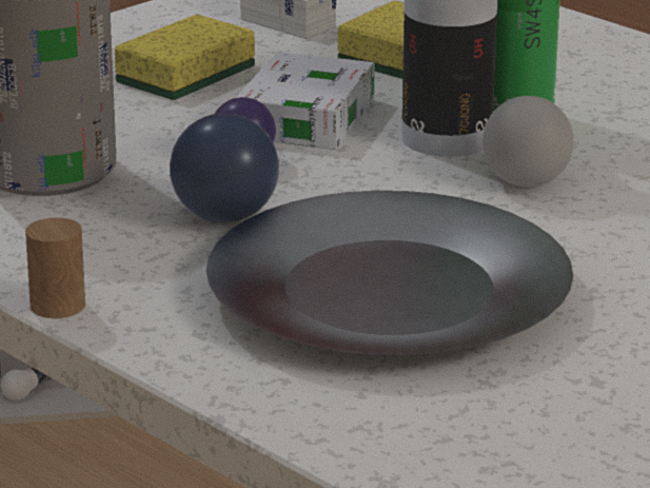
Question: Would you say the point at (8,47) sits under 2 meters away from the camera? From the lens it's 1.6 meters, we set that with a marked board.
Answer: Yes.

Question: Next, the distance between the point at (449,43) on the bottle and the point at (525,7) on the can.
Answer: Straight line: 0.08 meters.

